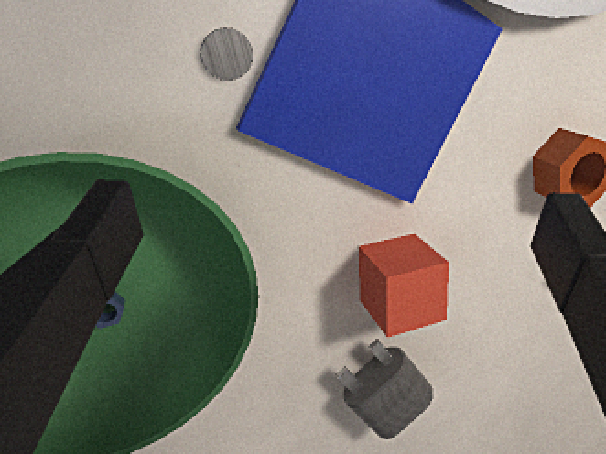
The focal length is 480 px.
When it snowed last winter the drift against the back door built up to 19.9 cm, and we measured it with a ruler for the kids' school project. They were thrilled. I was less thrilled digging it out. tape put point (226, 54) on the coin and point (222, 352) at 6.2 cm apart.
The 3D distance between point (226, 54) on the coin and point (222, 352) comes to 6.2 cm.
